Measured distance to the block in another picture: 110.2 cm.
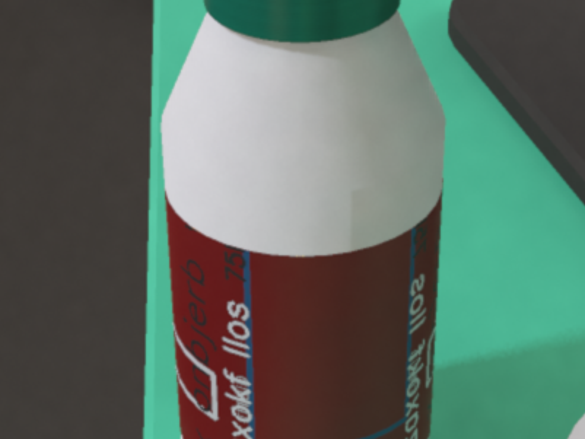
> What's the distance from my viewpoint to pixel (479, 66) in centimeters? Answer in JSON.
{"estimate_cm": 42.4}
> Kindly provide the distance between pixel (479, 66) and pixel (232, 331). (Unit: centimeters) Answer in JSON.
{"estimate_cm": 18.6}
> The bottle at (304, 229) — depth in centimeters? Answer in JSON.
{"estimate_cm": 24.3}
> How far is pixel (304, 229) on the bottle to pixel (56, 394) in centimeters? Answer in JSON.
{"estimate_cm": 135.2}
